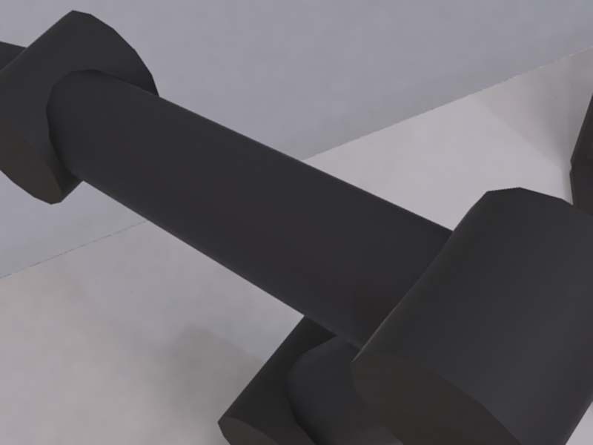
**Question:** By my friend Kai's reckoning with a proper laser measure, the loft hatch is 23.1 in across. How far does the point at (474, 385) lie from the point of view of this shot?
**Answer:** about 14.3 in

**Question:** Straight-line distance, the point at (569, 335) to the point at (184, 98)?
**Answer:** about 56.8 in

